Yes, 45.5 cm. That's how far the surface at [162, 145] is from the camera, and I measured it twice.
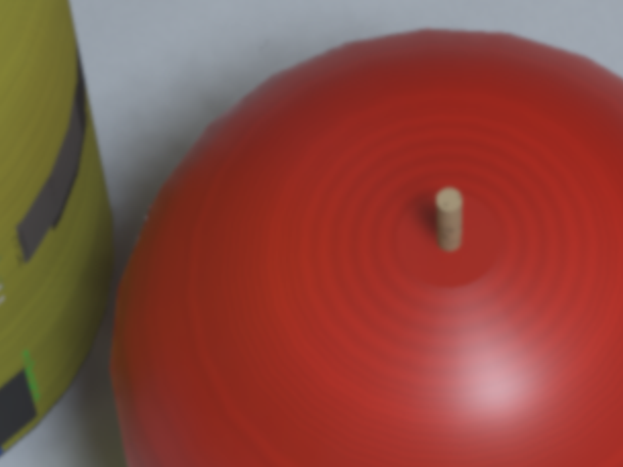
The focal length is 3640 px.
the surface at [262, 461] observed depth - 37.6 cm
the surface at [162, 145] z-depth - 45.5 cm
